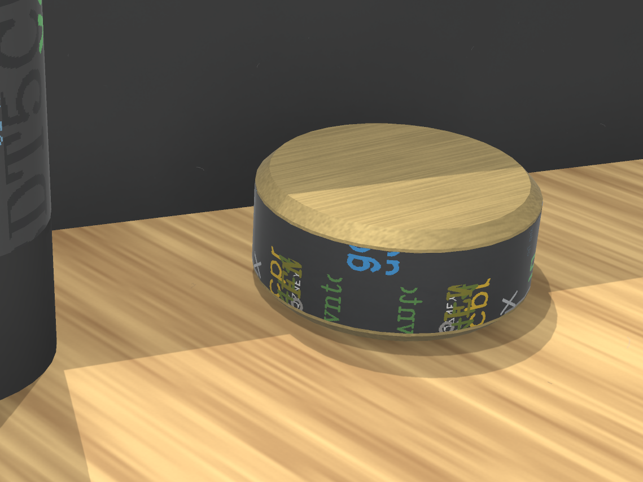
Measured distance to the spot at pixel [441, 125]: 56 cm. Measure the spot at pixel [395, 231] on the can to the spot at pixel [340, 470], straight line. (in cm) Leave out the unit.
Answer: 9
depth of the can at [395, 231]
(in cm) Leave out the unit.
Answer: 42.8
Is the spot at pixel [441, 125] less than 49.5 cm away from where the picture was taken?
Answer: nope
